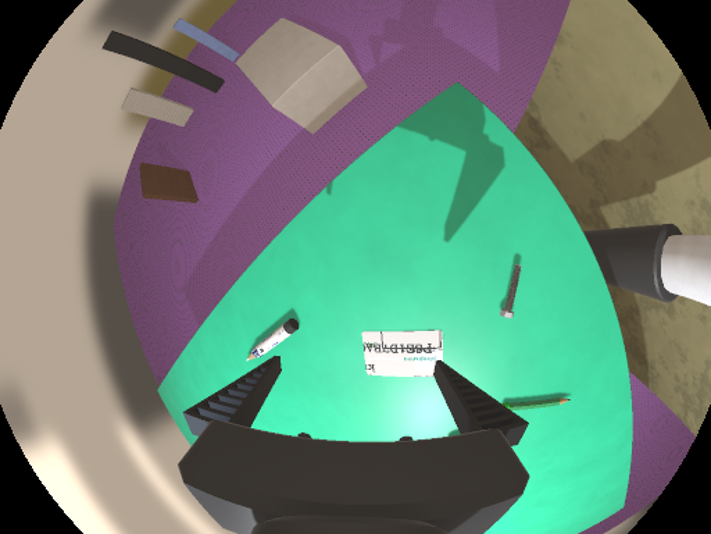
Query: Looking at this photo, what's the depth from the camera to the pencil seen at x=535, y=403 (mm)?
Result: around 174 millimeters
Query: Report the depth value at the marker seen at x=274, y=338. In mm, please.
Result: around 280 millimeters
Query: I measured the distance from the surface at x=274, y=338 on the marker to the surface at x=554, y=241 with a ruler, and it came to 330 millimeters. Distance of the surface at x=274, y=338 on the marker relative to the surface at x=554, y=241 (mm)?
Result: 330 millimeters
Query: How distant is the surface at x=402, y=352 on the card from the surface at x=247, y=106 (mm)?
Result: around 1915 millimeters
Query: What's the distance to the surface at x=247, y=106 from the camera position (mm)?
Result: around 1362 millimeters
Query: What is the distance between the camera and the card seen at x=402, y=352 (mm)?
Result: around 233 millimeters
